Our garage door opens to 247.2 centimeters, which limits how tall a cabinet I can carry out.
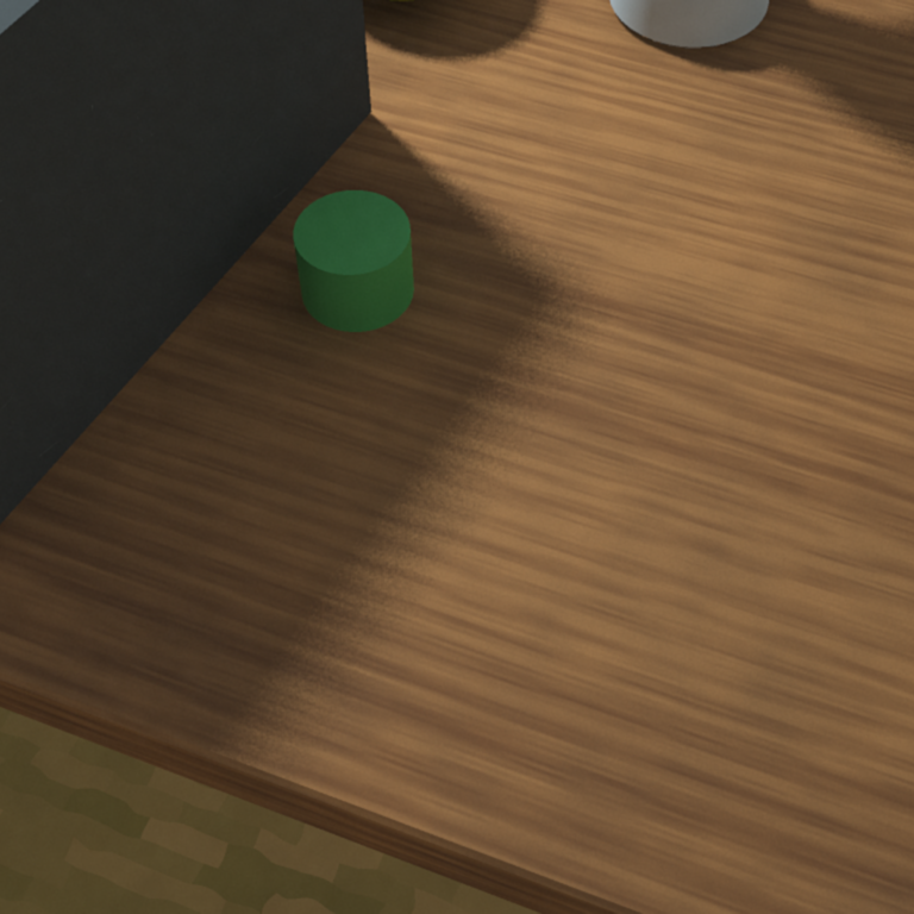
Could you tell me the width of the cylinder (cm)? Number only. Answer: 4.3
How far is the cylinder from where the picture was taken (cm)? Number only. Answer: 58.9
